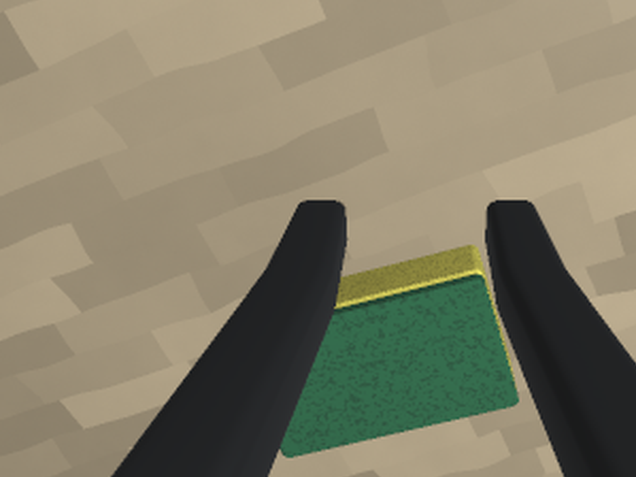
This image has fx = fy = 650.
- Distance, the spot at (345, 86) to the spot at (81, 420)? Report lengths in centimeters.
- About 22.8 cm
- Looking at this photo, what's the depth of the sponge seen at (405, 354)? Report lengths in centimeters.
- About 29.1 cm
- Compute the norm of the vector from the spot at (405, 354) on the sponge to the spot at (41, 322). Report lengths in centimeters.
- About 17.2 cm
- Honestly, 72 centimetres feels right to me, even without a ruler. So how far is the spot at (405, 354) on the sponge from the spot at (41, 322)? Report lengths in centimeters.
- About 17.2 cm
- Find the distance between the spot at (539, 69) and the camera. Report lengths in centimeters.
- About 24.2 cm
